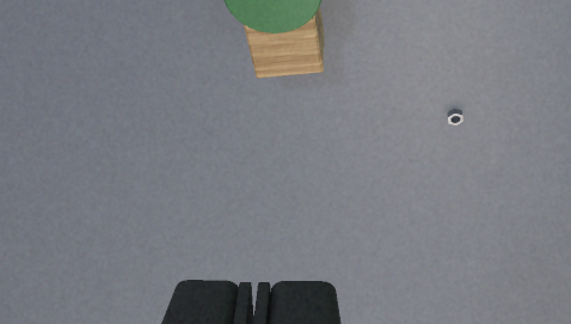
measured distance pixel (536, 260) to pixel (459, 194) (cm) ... 10.7
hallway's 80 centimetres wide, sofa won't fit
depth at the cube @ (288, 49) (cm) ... 43.7
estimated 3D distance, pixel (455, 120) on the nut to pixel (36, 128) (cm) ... 28.5
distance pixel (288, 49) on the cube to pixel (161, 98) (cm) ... 11.8
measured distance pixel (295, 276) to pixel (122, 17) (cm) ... 27.7
